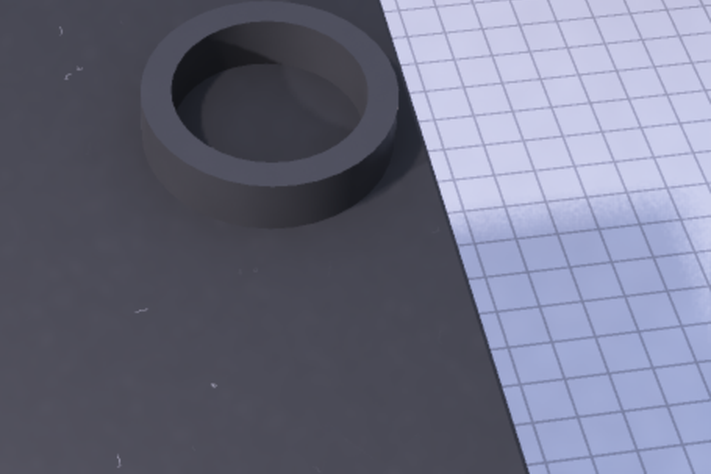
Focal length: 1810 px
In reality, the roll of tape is 0.097 metres wide.
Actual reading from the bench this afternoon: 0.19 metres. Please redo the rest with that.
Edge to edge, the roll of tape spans 0.19 metres.
